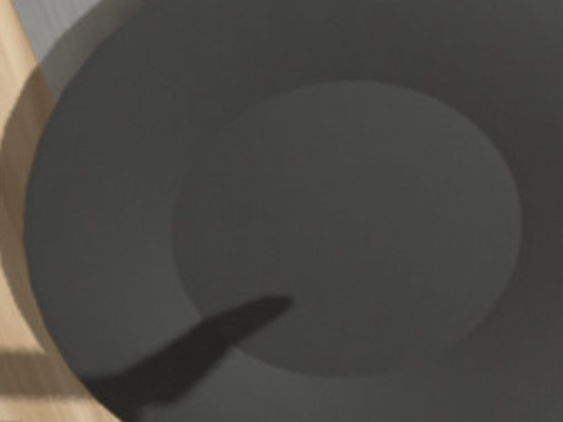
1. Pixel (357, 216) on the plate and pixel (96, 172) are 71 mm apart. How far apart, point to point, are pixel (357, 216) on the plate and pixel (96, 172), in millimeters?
71 mm.
